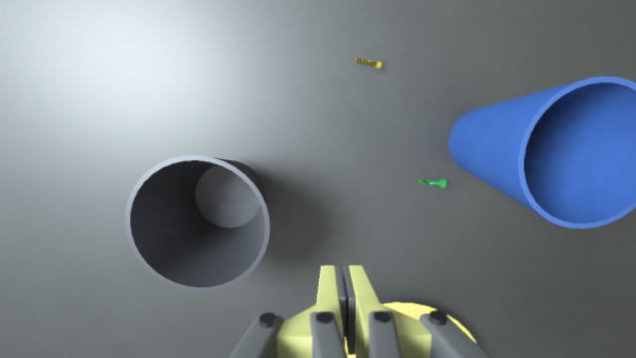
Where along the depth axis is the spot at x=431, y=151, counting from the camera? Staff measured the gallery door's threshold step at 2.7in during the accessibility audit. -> roughly 11.2in
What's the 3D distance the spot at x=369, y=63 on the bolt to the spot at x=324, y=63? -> roughly 1.5in
